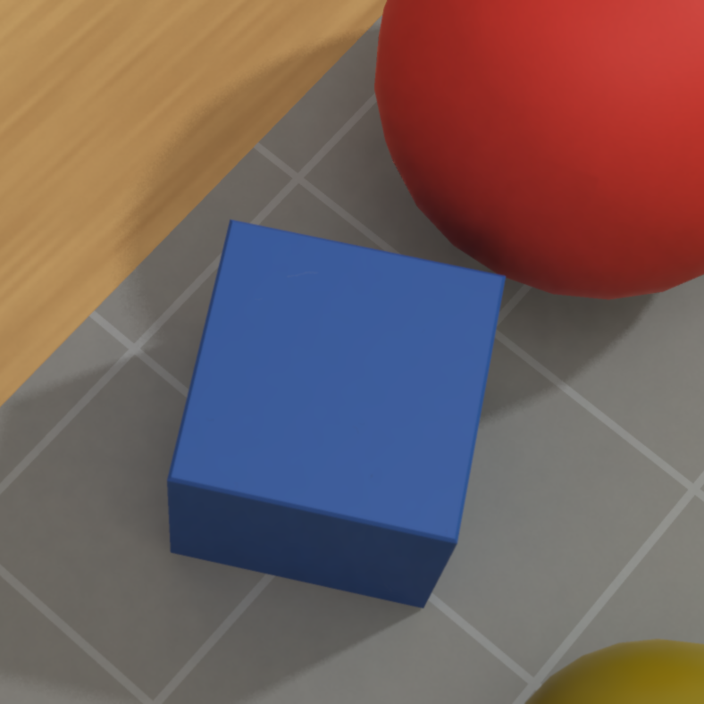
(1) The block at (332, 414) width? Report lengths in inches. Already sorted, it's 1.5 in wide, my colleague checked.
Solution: 1.5 in.
